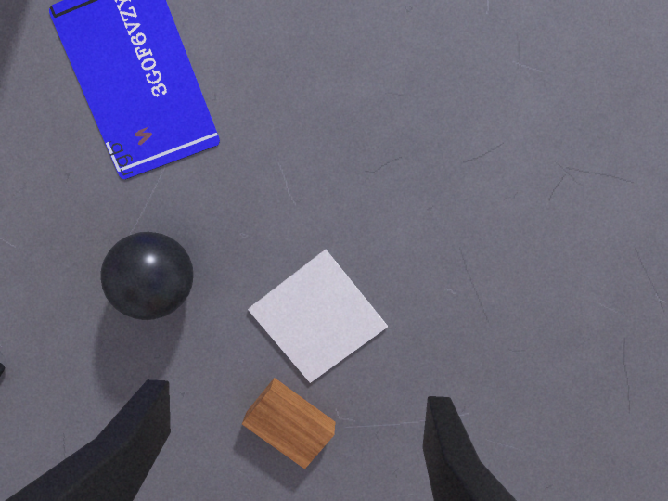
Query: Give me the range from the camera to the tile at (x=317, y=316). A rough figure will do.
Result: 29 centimetres.
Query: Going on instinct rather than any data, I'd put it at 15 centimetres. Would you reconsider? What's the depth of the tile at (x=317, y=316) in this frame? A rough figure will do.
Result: Depth: 29 centimetres.
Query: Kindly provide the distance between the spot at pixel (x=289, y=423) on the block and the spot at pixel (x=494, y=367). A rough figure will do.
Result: It comes to 11 centimetres.
